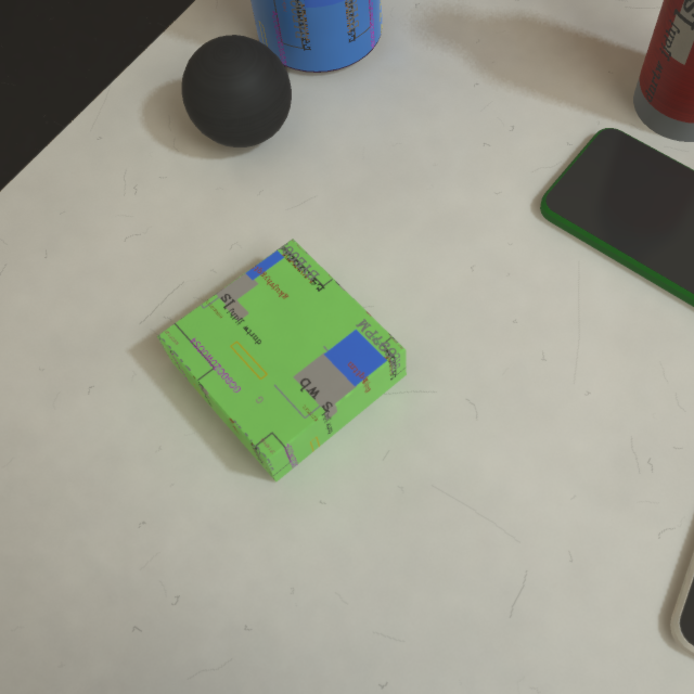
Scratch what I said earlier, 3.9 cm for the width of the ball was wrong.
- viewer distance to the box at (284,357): 37.2 cm
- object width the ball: 5.4 cm
